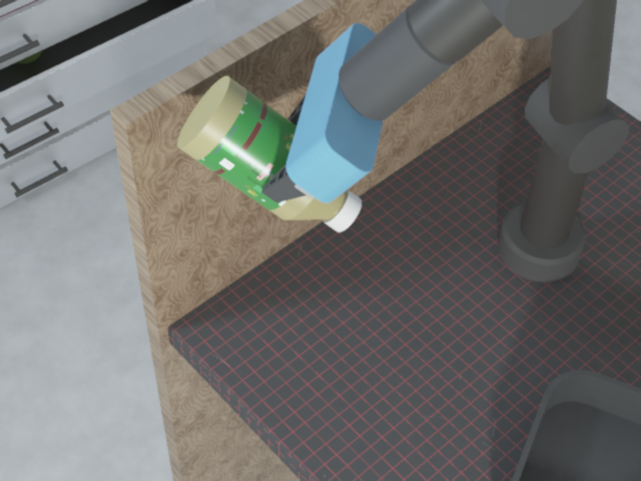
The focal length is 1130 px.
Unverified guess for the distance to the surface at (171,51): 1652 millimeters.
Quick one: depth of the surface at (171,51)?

2156 millimeters

